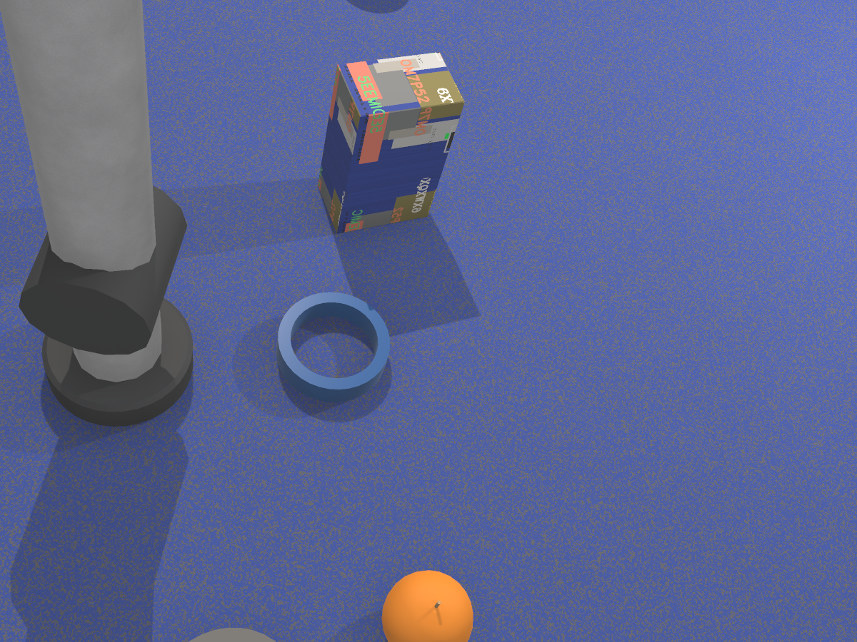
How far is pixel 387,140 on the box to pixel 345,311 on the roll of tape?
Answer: 15.7 cm
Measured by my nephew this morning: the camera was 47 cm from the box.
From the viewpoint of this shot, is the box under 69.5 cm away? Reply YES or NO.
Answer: YES
